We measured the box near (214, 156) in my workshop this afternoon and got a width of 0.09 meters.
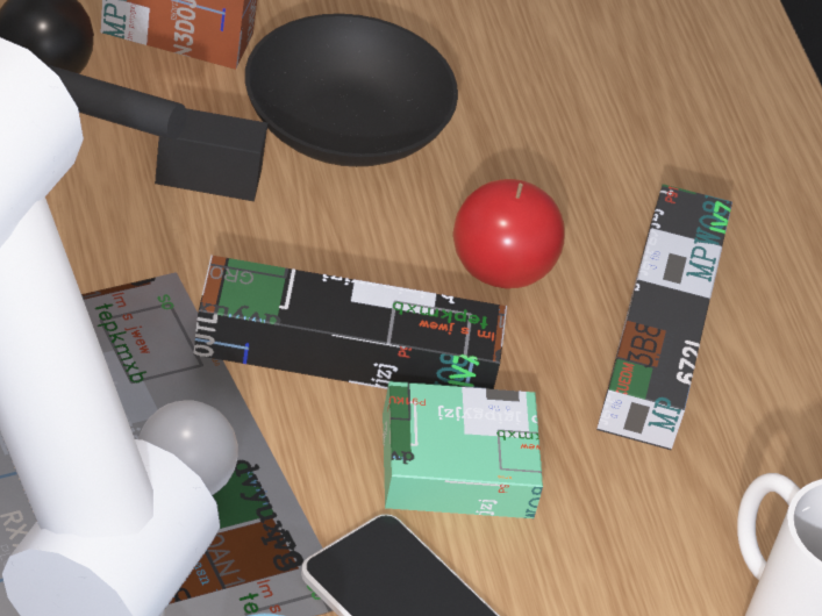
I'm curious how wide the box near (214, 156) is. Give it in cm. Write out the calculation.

Actual size: about 9.0 cm (your figure)
Answer: 9.0 cm
